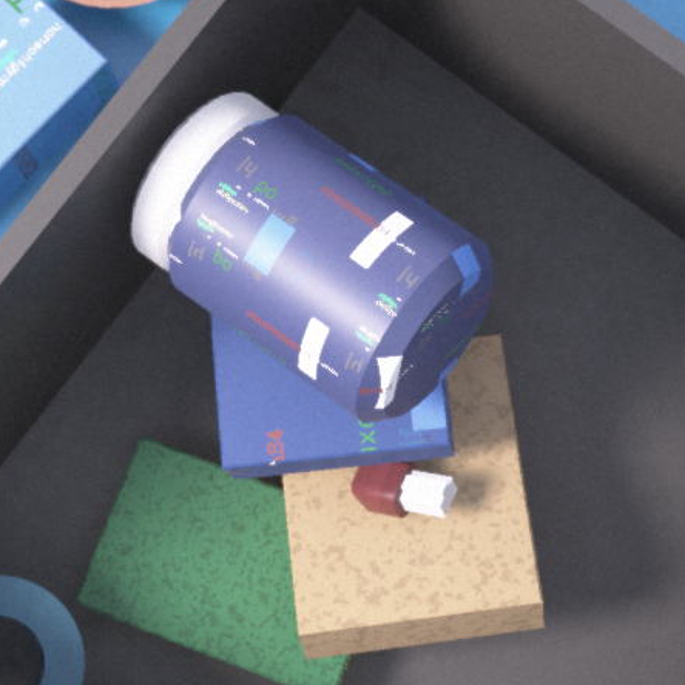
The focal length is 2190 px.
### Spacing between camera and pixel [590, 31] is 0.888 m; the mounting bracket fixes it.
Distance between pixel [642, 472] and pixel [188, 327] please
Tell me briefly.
0.231 m

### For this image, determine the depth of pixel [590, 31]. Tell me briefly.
No need to estimate: it's 0.888 m.

